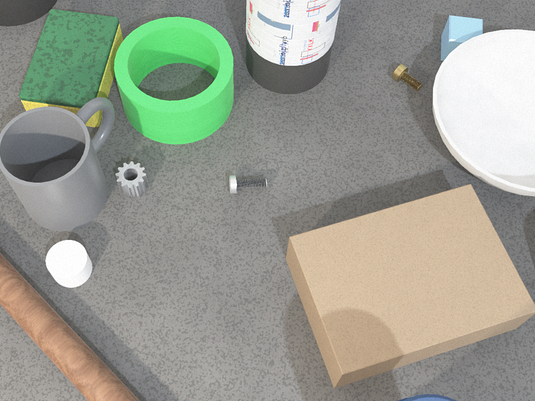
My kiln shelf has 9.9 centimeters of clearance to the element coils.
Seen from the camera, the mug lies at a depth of 56.2 centimeters.
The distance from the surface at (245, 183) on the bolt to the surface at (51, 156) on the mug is 16.1 centimeters.
